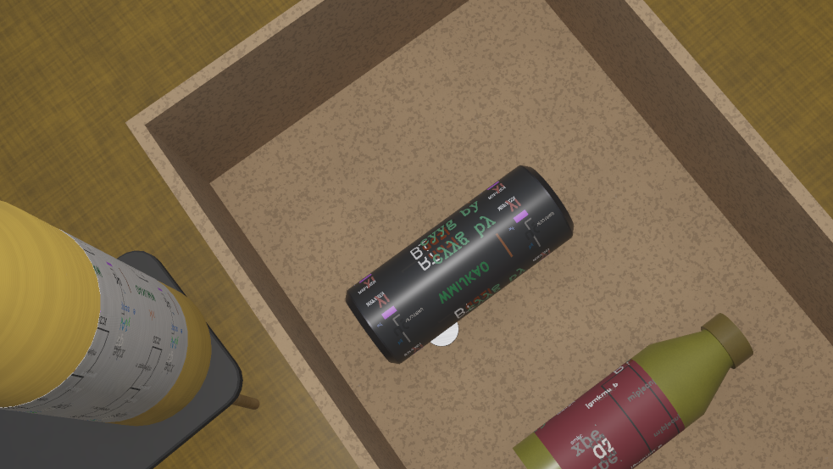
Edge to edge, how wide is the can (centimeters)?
5.2 cm.
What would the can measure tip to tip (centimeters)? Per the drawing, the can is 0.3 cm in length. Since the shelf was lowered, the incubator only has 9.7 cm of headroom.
It looks closer to 13.2 cm, so I'd double-check that 0.3 cm.
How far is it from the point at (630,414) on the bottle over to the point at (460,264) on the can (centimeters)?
12.5 cm.
